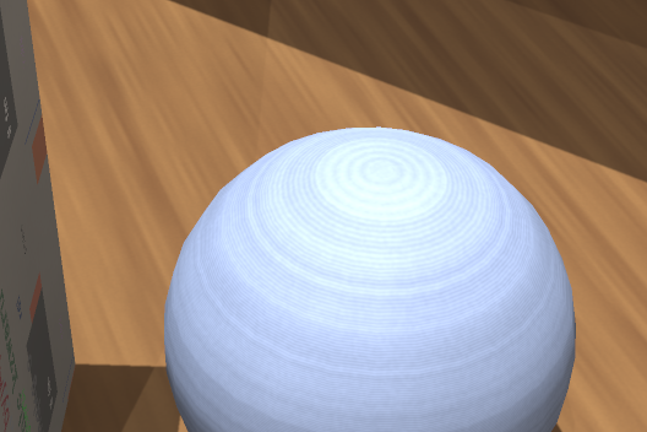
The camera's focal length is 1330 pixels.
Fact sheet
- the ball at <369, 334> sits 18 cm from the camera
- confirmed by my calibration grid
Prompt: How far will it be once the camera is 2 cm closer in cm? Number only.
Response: 16

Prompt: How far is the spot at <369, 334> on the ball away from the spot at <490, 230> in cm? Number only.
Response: 2.5

